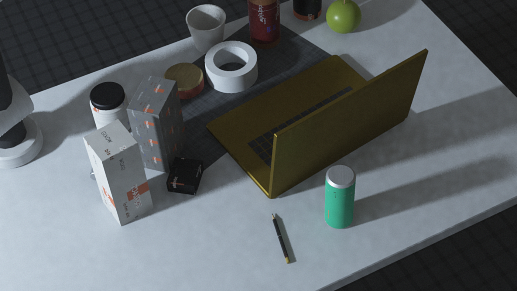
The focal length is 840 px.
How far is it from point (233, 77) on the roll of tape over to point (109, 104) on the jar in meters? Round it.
0.3
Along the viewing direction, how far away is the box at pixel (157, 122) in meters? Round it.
1.5
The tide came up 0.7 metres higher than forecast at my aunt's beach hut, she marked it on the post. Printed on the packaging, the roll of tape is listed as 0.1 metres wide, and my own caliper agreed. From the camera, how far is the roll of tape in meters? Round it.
1.6
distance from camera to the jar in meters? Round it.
1.5
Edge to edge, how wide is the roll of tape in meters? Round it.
0.1
